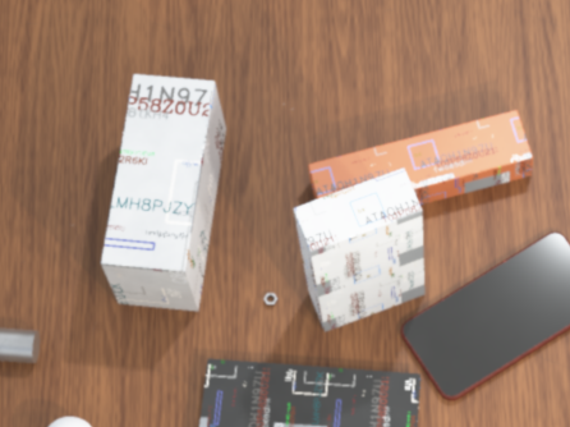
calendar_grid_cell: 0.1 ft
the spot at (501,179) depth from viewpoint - 5.6 ft
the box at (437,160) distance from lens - 5.5 ft
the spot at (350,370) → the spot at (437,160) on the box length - 0.6 ft
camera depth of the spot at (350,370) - 5.4 ft
